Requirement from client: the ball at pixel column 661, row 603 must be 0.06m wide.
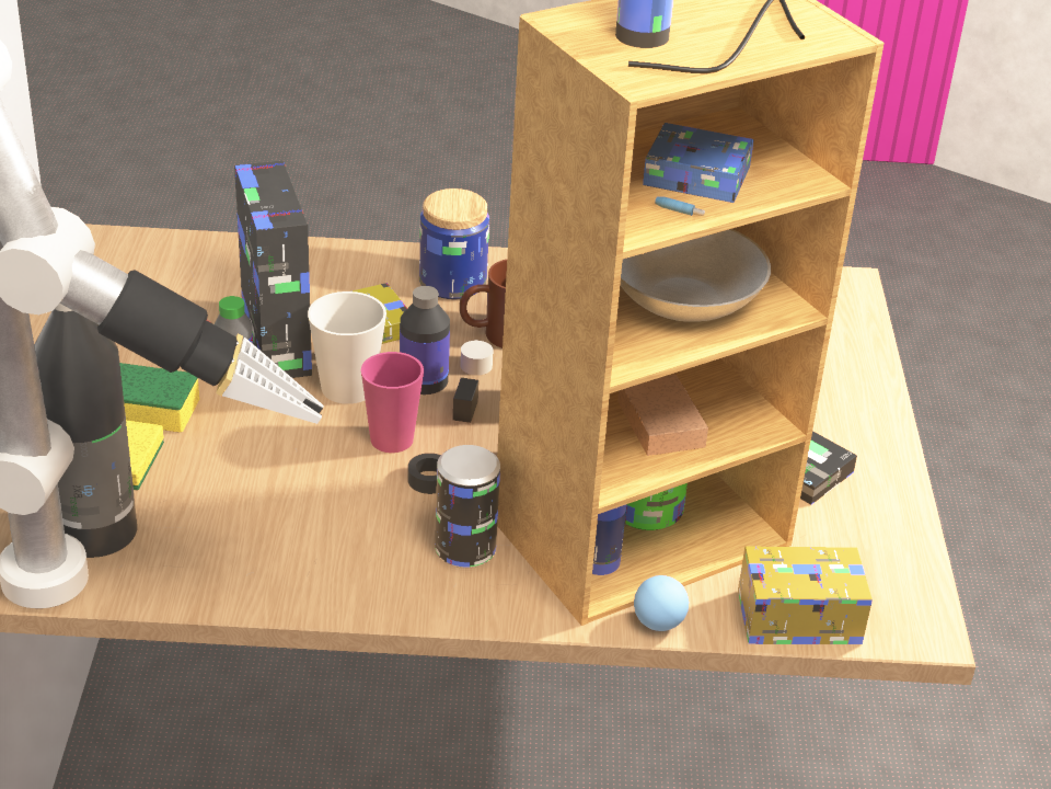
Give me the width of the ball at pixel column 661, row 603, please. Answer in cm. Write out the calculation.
Depth ≈ 180.8 cm
Edges: (634, 603), (688, 603)
Size in the image = 688 − 634 = 54 px
Focal length ≈ 1770 px
Physical size = depth × size in the image ÷ focal length = 180.8 × 54 ÷ 1770 = 5.5 cm
